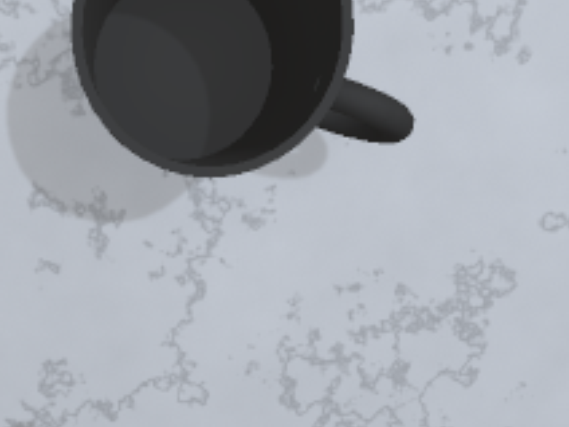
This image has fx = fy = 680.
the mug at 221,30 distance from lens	0.275 metres
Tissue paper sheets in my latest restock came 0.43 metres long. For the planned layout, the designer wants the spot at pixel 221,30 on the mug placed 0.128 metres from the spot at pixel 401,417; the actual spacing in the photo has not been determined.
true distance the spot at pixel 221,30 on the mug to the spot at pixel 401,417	0.184 metres
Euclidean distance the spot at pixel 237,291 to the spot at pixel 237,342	0.023 metres
